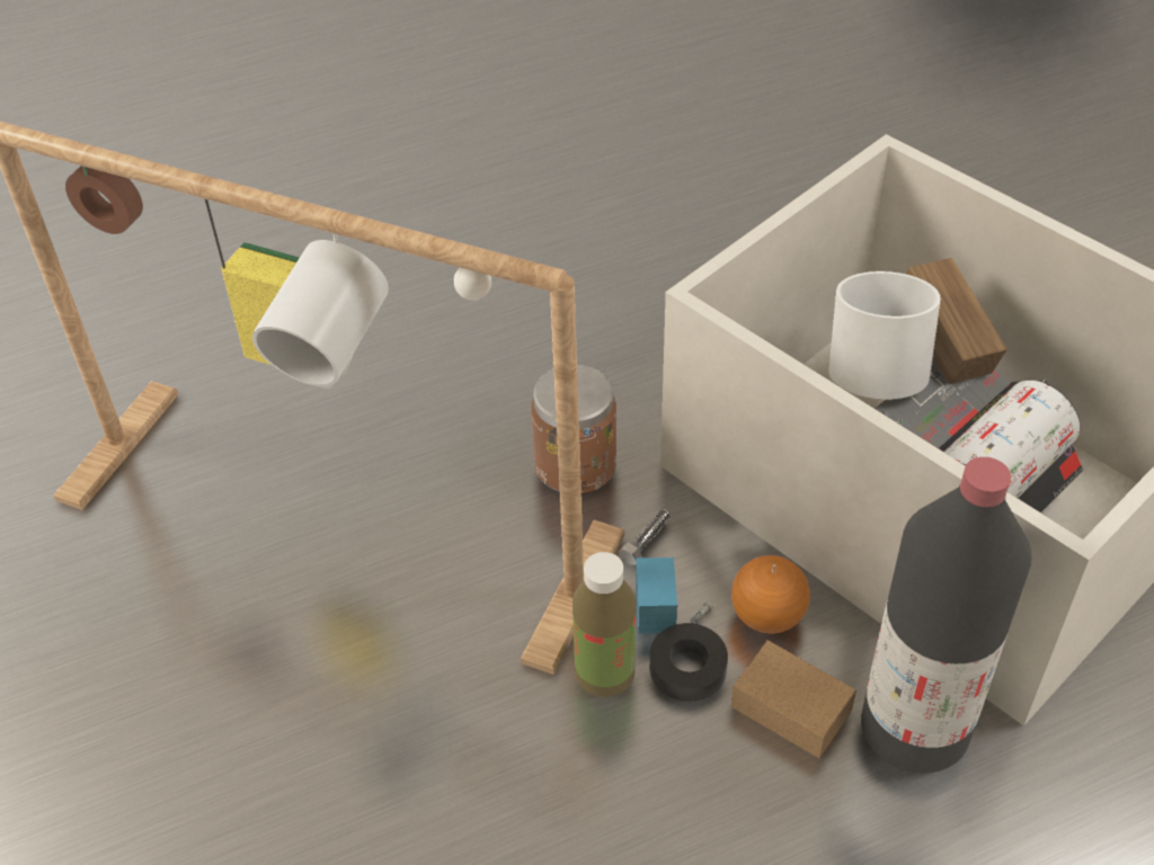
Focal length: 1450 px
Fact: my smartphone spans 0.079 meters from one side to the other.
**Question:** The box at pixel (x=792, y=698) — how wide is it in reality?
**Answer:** 0.061 meters

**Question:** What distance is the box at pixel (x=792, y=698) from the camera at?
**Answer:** 1.151 meters

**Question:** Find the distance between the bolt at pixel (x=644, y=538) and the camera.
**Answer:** 1.287 meters

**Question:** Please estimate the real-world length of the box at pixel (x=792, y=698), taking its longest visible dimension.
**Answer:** 0.087 meters

